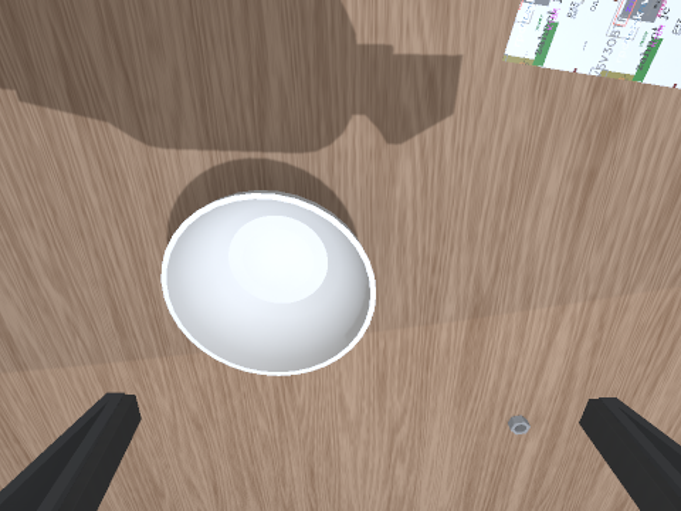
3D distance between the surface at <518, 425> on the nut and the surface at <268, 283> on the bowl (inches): 9
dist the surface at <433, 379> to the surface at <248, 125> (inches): 8.7
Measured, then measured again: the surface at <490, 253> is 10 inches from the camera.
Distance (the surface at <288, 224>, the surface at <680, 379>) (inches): 11.7
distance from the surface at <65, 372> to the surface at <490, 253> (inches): 12.8
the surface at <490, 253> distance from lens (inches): 10
